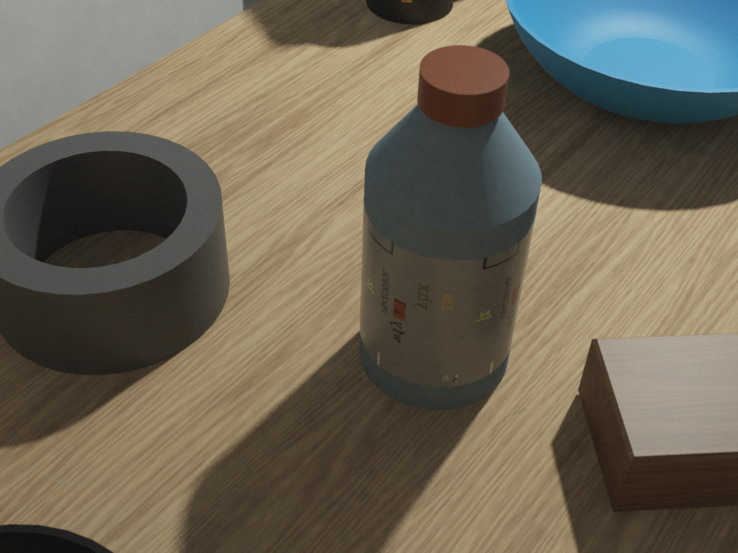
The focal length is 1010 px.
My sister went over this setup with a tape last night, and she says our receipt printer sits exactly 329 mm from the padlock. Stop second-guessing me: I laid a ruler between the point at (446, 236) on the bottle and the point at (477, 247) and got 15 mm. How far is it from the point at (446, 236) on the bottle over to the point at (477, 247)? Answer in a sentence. No need to estimate: it's 15 mm.
